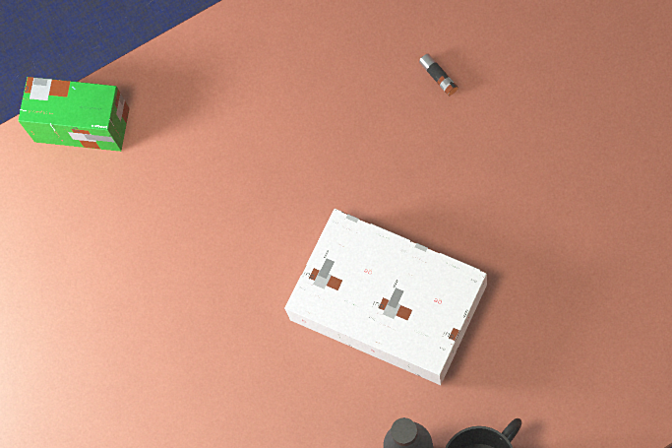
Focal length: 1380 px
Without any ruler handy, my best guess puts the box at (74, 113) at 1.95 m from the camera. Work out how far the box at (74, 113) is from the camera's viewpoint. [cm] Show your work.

Physical span ≈ 13.8 cm
Edge pixels: (21, 108), (127, 119)
Span in the image = √((127 - 21)² + (119 - 108)²) = 107 px
Depth = focal length × physical span / span in the image = 1380 × 13.8 / 107 = 178.0 cm
